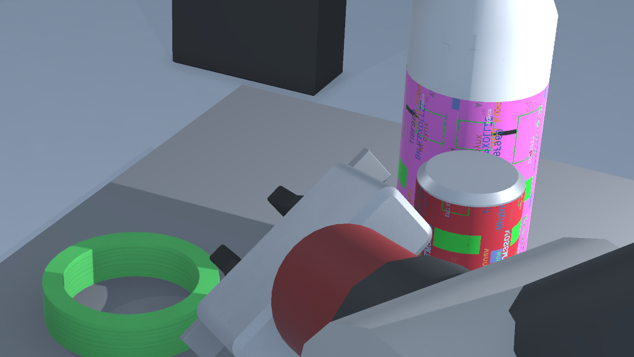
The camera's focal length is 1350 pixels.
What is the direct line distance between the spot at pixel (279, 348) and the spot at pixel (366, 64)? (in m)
~2.514 m
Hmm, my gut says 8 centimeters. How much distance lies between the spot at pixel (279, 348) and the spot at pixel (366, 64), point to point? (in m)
That's roughly 2.514 m.
